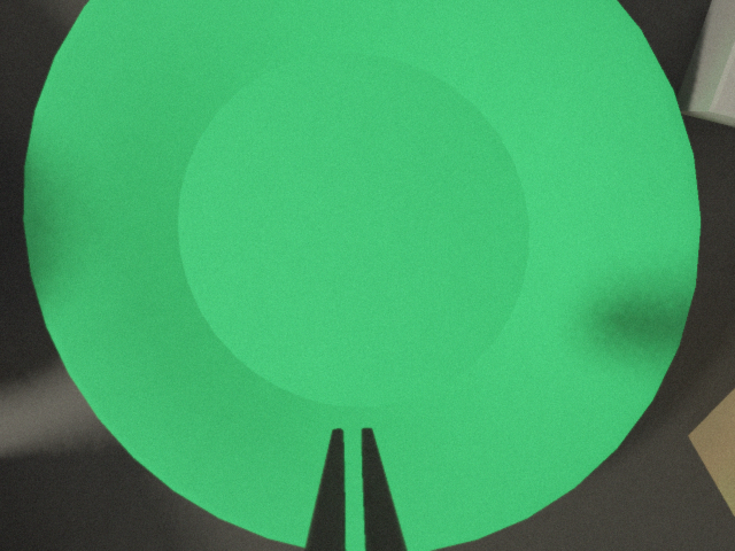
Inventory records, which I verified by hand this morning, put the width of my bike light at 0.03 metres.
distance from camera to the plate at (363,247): 0.2 metres
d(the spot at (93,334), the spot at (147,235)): 0.034 metres
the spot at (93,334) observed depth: 0.208 metres
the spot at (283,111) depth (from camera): 0.196 metres
